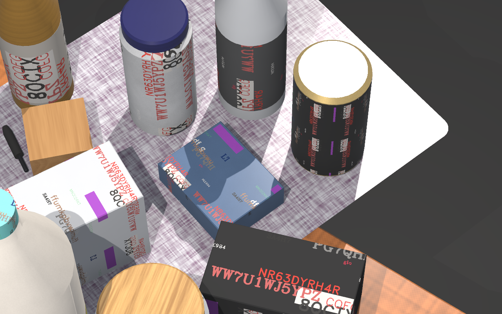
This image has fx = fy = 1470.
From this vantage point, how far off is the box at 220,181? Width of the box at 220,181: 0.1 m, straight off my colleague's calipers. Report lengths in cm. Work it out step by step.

True size = 10.0 cm (from the question)
Edges: (186, 144), (256, 221)
Apparent size = sqrt((256 - 186)**2 + (221 - 144)**2) = 104 px
Depth = focal length * true size / apparent size = 1470 * 10.0 / 104 = 141.3 cm
